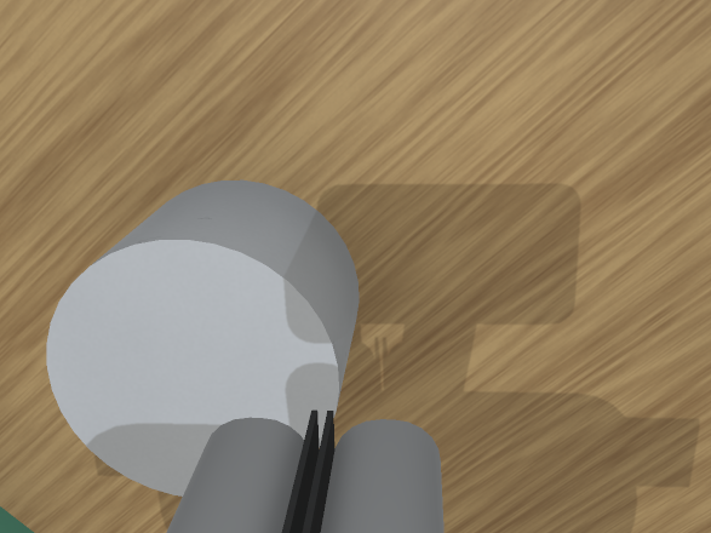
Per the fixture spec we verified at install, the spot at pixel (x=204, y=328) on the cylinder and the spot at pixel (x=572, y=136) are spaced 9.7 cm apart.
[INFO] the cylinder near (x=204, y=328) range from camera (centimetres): 15.2
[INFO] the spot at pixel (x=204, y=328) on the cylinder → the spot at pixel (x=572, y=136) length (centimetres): 9.7
